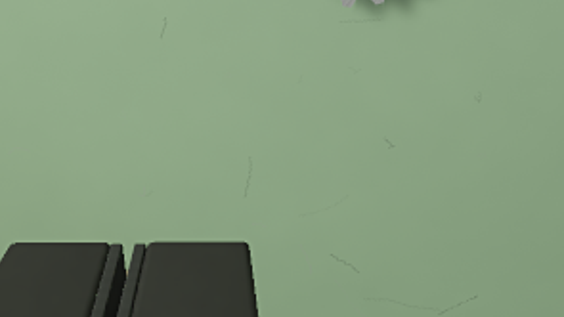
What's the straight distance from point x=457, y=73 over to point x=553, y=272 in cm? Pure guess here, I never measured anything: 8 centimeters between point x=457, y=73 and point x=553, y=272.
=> 11 centimeters
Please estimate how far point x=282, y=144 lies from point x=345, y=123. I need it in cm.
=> 3 centimeters
